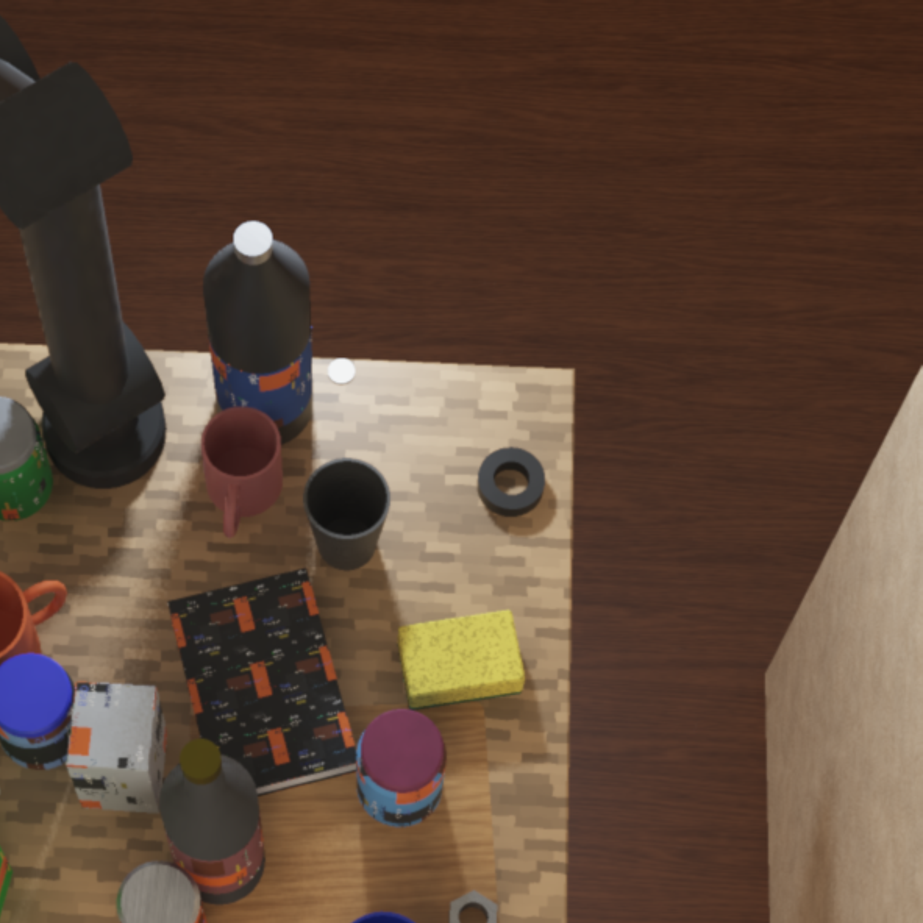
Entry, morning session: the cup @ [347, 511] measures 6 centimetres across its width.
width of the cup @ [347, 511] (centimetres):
6
